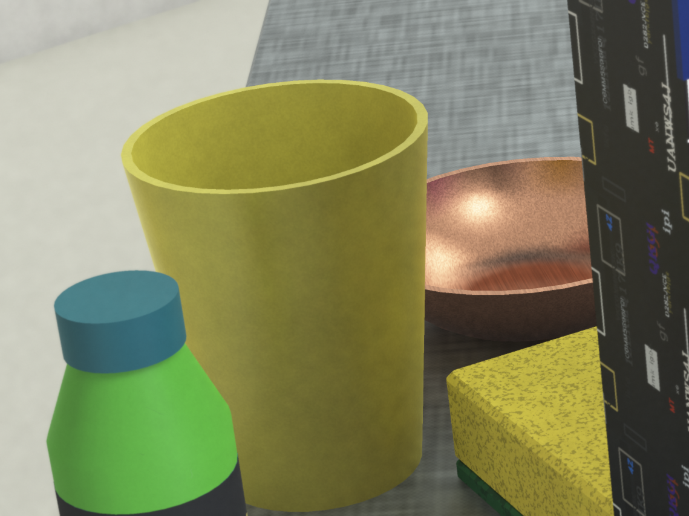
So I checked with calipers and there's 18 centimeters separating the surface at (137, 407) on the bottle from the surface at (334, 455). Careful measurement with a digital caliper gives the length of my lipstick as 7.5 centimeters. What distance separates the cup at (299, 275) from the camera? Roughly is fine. 91 centimeters.
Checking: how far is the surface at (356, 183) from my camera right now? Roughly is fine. 90 centimeters.
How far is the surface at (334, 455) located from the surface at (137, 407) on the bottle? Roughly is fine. 18 centimeters.
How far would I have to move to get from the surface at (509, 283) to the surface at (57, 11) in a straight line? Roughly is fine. 416 centimeters.
